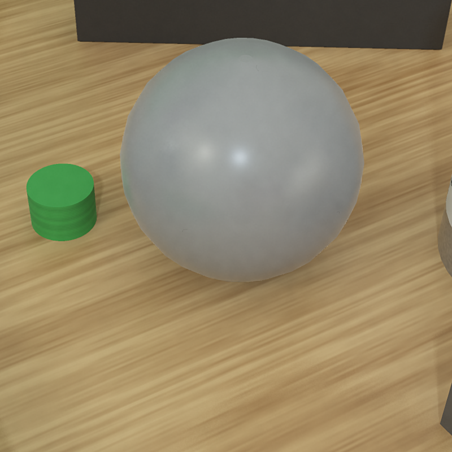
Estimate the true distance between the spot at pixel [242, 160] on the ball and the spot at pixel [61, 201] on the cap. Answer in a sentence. A string stretched from the spot at pixel [242, 160] on the ball to the spot at pixel [61, 201] on the cap would measure 7.3 cm.
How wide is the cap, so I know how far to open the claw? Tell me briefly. For the cap, the width is 2 cm.
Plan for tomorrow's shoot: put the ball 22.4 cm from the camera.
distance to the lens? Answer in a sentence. The distance from the camera to the ball is 24.4 cm.
